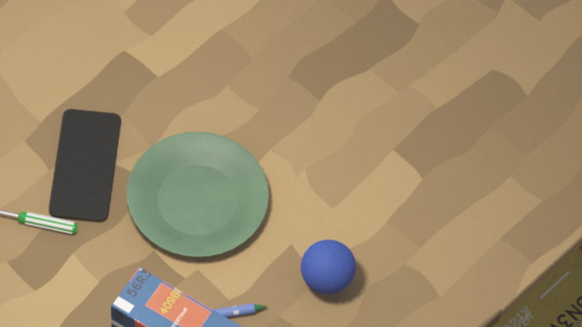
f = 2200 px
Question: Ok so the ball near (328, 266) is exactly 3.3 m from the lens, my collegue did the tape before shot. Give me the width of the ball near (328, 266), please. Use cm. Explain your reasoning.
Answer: Distance = 330.0 cm, as given
Endpoints: (301, 267), (356, 267)
Apparent size = 356 - 301 = 55 px
Physical size = distance × apparent size / focal length = 330.0 × 55 / 2200 = 8.2 cm
